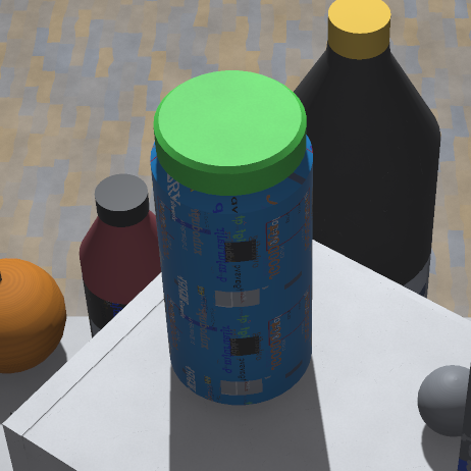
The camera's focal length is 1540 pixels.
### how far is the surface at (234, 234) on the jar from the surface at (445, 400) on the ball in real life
11.9 cm

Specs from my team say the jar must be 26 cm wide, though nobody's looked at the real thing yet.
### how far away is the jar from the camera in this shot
57.5 cm

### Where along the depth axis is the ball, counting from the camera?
62.8 cm

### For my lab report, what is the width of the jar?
6 cm

